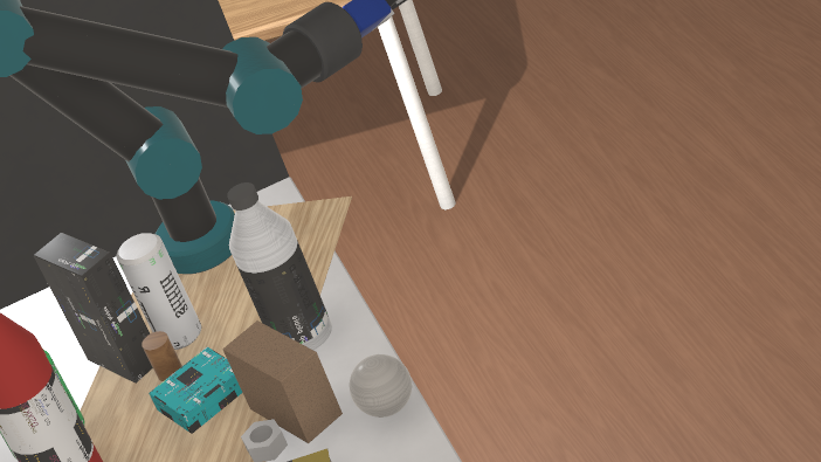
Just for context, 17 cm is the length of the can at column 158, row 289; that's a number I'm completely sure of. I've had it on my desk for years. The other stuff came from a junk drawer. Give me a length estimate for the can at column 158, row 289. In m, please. 0.17 m
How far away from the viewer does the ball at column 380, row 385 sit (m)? 2.16 m
